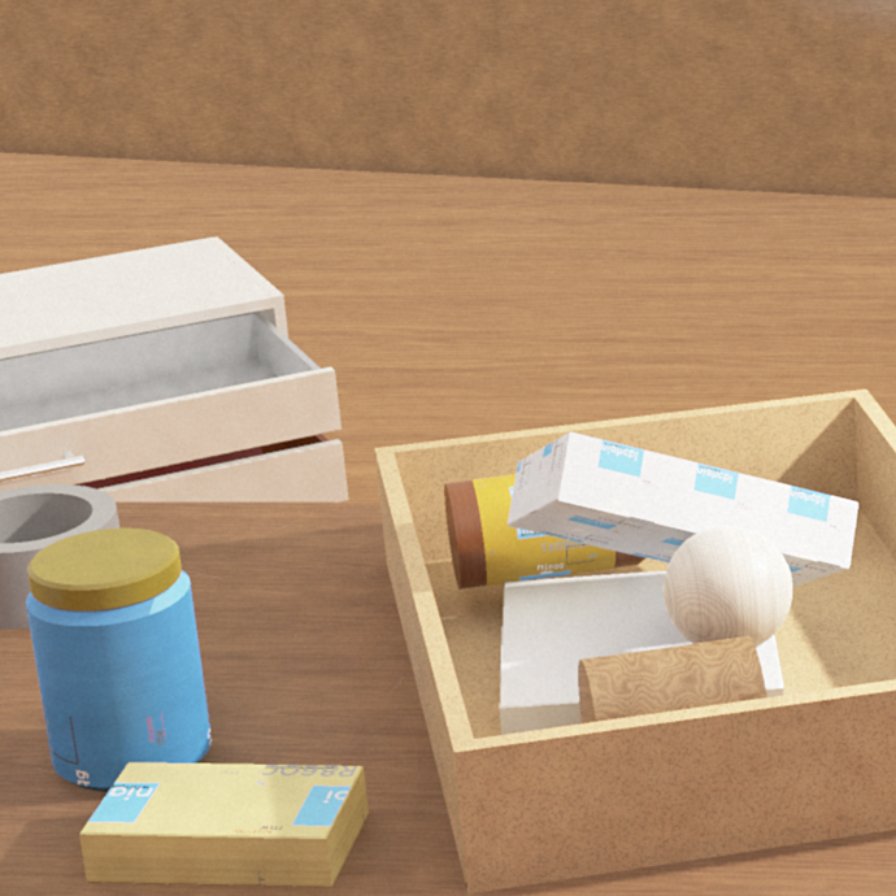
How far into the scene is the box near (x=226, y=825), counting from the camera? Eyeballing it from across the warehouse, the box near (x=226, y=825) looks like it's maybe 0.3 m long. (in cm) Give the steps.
Actual size ≈ 12.9 cm
Opposite edges: (87, 822), (361, 826)
Apparent size = √((361 − 87)² + (826 − 822)²) = 274 px
Focal length ≈ 2740 px
Depth = focal length × actual size ÷ apparent size = 2740 × 12.9 ÷ 274 = 129.0 cm
